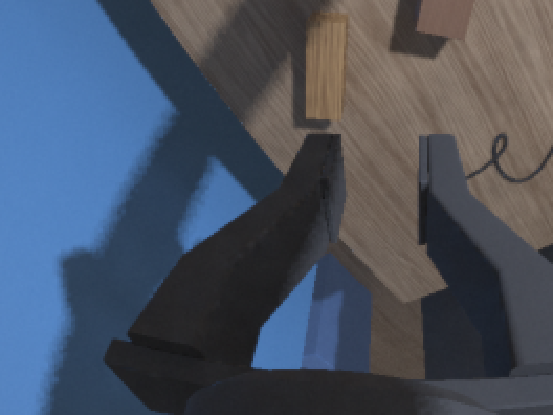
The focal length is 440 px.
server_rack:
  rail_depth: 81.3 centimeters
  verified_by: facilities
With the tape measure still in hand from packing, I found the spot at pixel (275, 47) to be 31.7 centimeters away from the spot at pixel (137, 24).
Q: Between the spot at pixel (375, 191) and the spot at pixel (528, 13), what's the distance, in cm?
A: 21.5 cm
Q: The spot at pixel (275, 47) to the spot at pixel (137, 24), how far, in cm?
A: 31.7 cm
